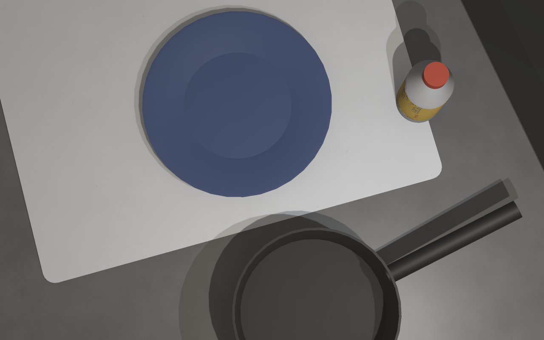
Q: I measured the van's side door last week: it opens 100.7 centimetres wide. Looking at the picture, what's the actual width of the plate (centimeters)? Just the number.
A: 24.8
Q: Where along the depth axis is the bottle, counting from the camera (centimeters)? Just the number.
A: 119.2
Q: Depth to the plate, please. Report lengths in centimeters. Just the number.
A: 131.5
